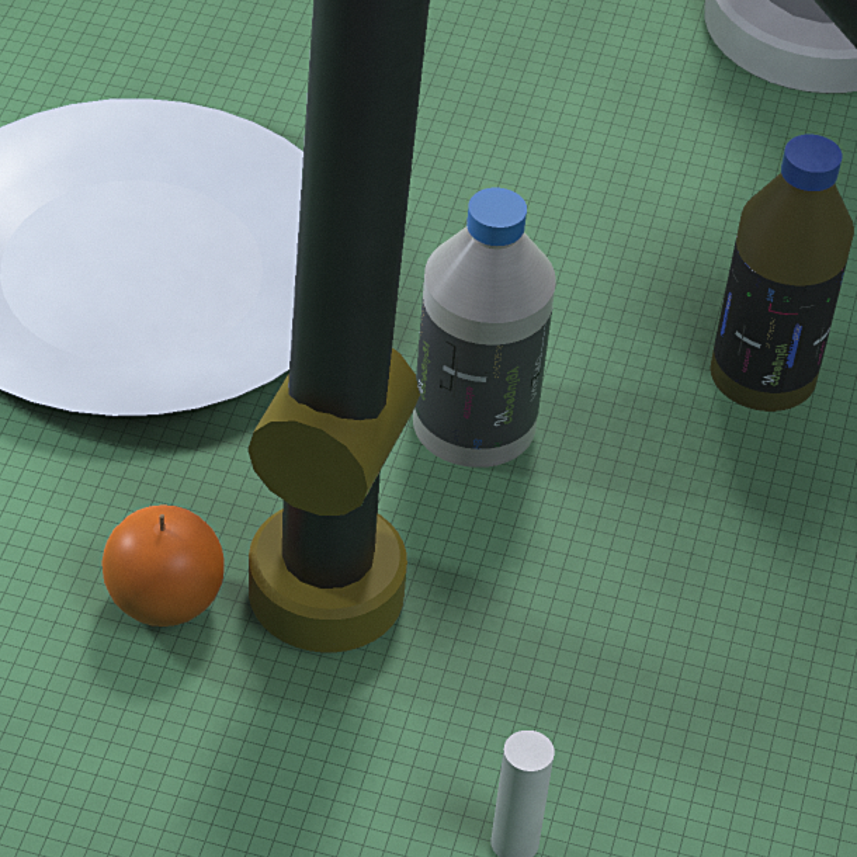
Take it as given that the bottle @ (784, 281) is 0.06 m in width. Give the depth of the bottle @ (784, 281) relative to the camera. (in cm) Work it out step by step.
Real size = 6.0 cm (from the question)
Endpoints: (732, 259), (840, 284)
Size in pixels = √((840 - 732)² + (284 - 259)²) = 111 px
Focal length ≈ 2630 px
Depth = focal length · real size / size in pixels = 2630 · 6.0 / 111 = 142.2 cm
